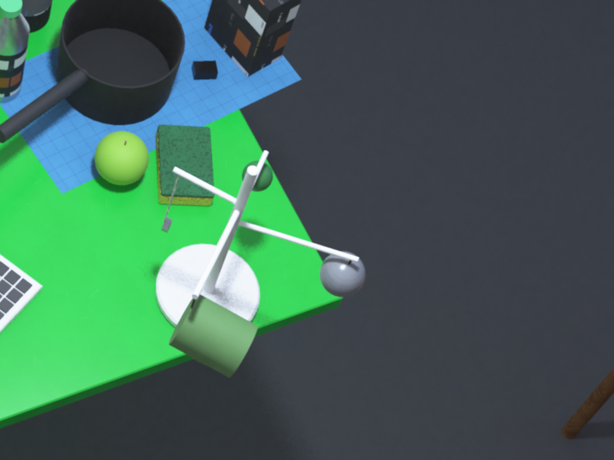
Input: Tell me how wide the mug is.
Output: Width-wise, the mug comes in at 0.3ft.
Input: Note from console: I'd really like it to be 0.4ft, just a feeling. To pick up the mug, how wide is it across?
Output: The true width of the mug is 0.3ft.
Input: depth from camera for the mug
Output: The distance from the camera to the mug is 6.9ft.
